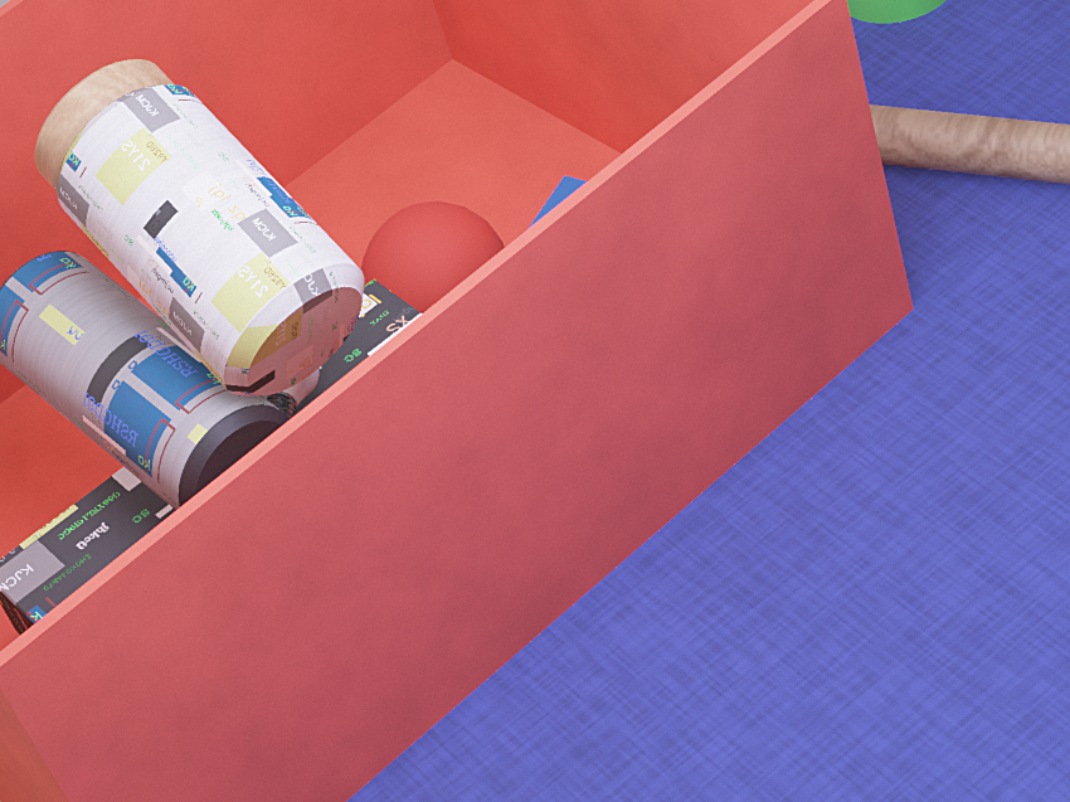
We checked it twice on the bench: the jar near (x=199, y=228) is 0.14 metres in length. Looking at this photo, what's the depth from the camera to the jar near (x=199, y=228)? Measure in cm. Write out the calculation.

Real size = 14.0 cm (from the question)
Opposite edges: (70, 92), (325, 362)
Apparent size = √((325 − 70)² + (362 − 92)²) = 371 px
Focal length ≈ 2920 px
Distance from the camera = focal length × real size / apparent size = 2920 × 14.0 / 371 = 110.2 cm
